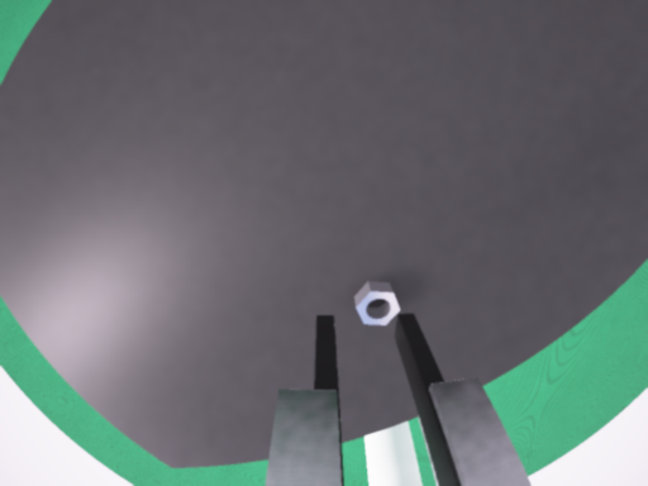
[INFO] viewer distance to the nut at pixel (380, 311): 19 centimeters
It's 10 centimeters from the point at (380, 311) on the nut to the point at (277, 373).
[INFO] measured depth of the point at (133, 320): 20 centimeters
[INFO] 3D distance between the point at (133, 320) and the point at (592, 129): 39 centimeters
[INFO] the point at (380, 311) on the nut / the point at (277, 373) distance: 10 centimeters
